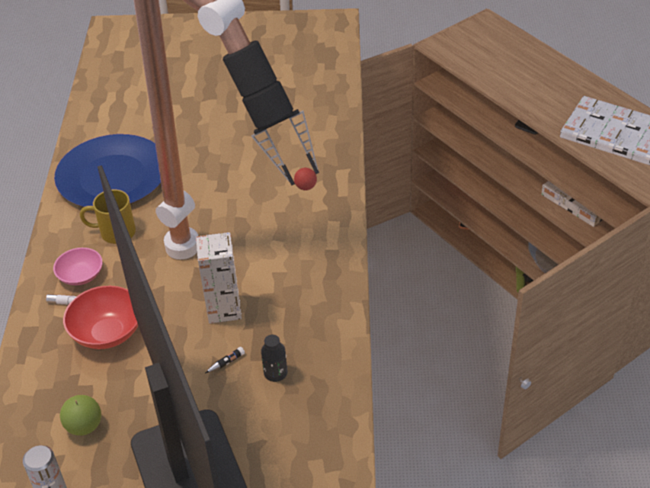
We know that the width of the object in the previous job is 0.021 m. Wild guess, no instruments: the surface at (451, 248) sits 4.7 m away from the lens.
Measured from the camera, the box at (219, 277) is 2.1 m away.
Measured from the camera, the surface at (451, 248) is 3.5 m away.
